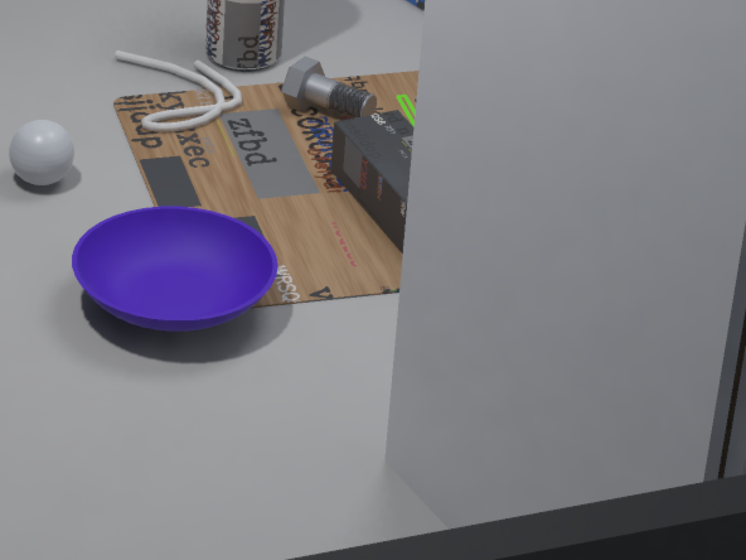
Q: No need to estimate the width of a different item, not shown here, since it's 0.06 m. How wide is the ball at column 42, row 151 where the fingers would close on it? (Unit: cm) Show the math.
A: Distance from the camera ≈ 179.4 cm
Edge pixels: (18, 129), (63, 174)
Apparent size = √((63 - 18)² + (174 - 129)²) = 64 px
Focal length ≈ 2840 px
Physical size = distance from the camera × apparent size / focal length = 179.4 × 64 / 2840 = 4.0 cm
